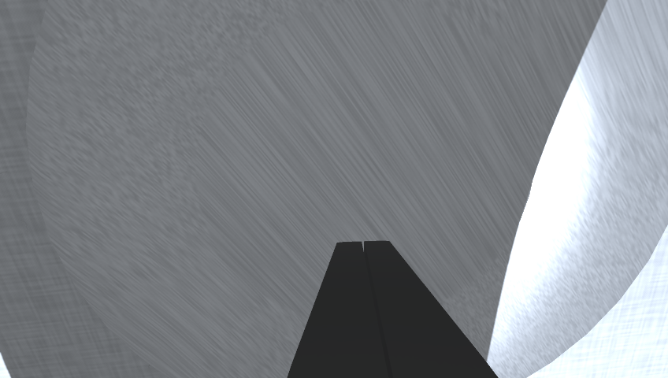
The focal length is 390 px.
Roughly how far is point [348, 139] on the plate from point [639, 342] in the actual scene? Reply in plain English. My estimate is 19.1 cm.
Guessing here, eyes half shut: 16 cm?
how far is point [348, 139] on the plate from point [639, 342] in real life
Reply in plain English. That's roughly 19.1 cm.
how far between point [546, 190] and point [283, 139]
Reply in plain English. 10.8 cm or so.
